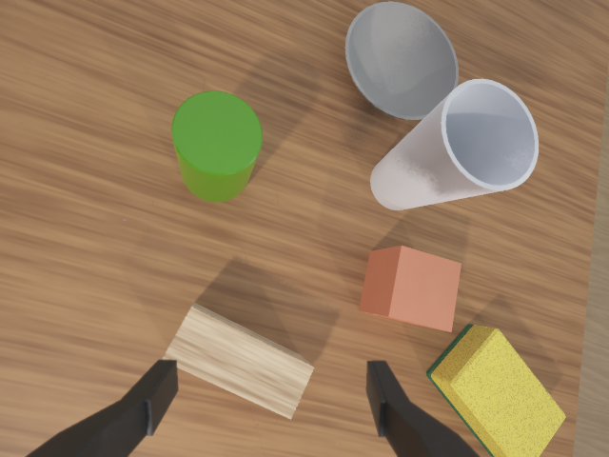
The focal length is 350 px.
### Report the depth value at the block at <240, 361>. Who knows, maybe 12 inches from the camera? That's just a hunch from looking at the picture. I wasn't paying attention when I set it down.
8.8 inches

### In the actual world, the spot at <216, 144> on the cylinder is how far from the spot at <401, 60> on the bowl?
8.7 inches

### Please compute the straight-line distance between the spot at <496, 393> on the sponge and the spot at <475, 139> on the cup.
7.7 inches

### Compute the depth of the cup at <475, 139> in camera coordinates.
10.1 inches

